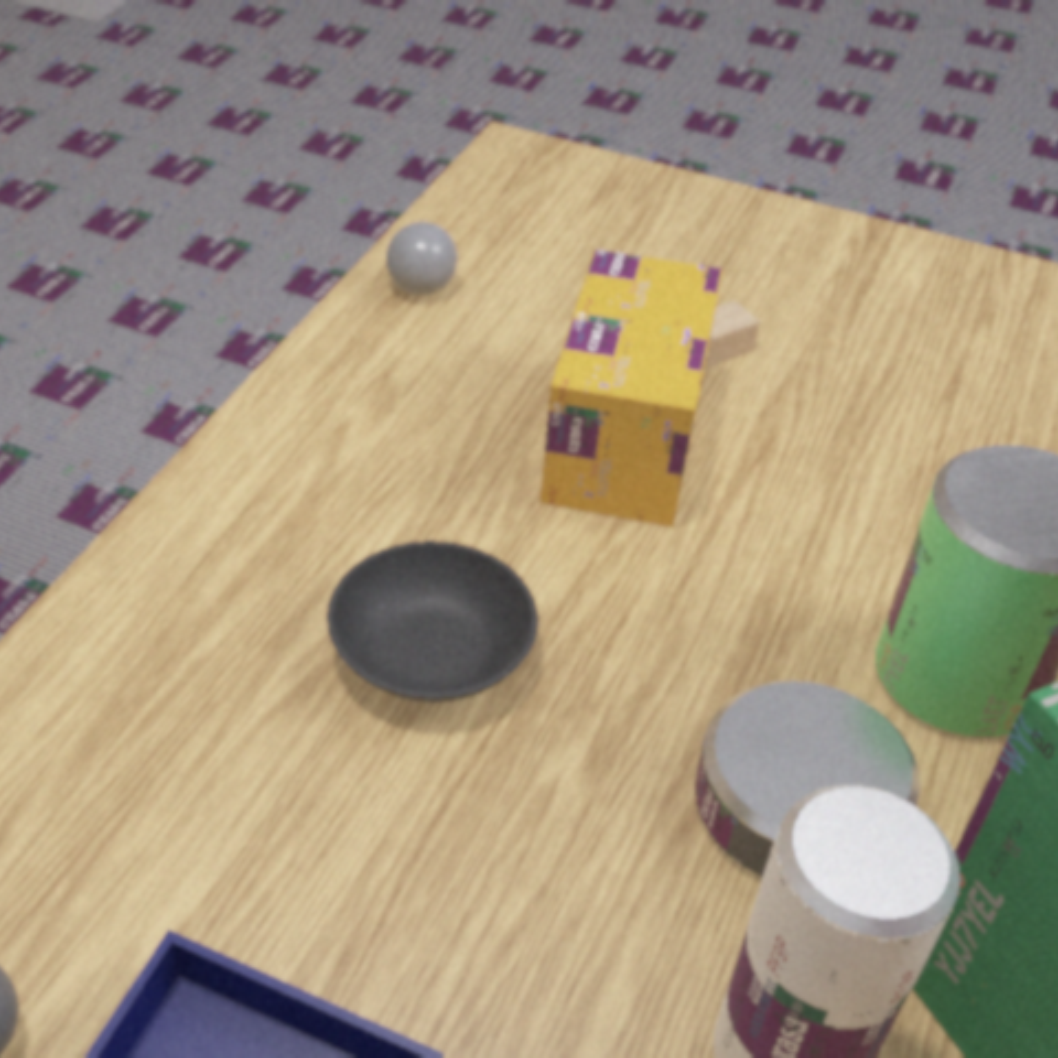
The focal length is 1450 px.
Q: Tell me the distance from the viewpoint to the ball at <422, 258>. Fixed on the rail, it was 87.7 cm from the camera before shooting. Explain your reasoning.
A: Depth = 87.7 cm, as given
So the depth is 87.7 cm.
